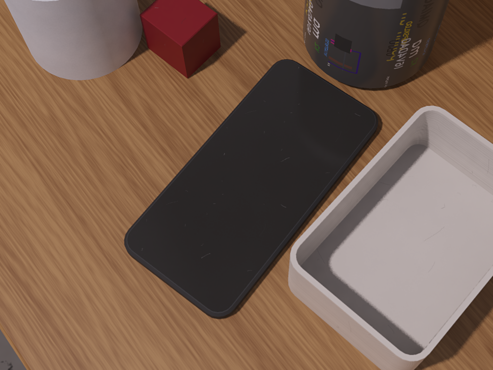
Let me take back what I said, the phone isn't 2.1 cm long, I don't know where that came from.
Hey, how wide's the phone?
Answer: I'd put it at 7.2 cm.
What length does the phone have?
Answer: I'd say 14.8 cm.
